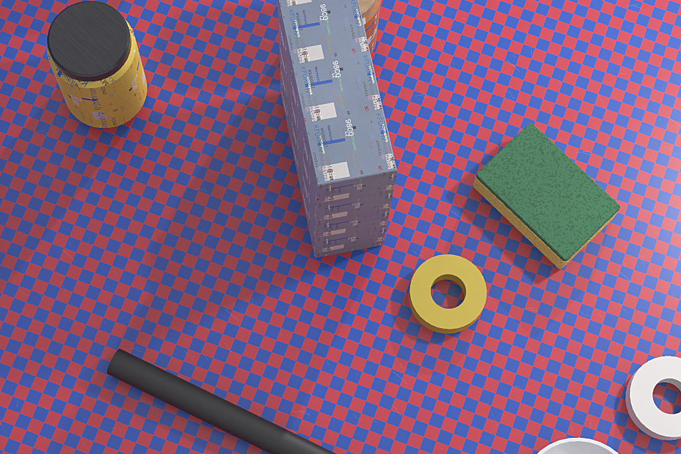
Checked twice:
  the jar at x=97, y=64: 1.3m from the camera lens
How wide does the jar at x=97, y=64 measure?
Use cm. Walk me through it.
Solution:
Depth ≈ 130.0 cm (from the question)
Edge pixels: (57, 80), (137, 48)
Span in the image = √((137 - 57)² + (80 - 48)²) = 86 px
Focal length ≈ 1510 px
Physical span = depth × span in the image / focal length = 130.0 × 86 / 1510 = 7.4 cm
